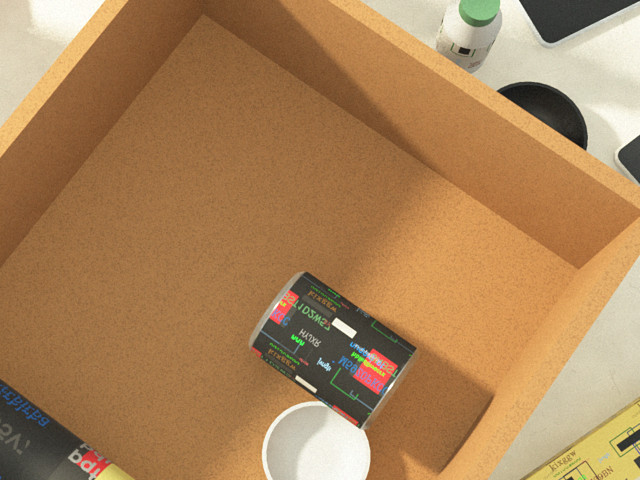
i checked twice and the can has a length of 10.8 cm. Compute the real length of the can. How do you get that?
True size = 10.8 cm (as stated)
No estimate is needed, so the answer is 10.8 cm.
